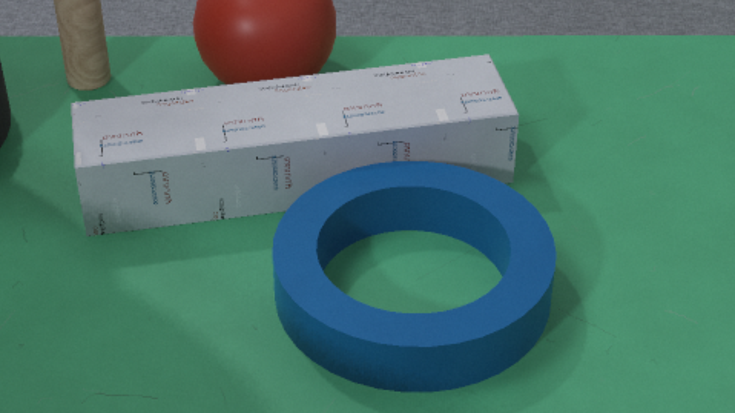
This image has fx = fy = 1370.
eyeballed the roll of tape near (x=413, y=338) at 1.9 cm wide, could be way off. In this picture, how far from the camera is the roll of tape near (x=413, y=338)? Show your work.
Real span ≈ 10.6 cm
Opposite edges: (273, 277), (553, 277)
Span in the image = 553 − 273 = 280 px
Distance from the camera = focal length × real span ÷ span in the image = 1370 × 10.6 ÷ 280 = 51.9 cm
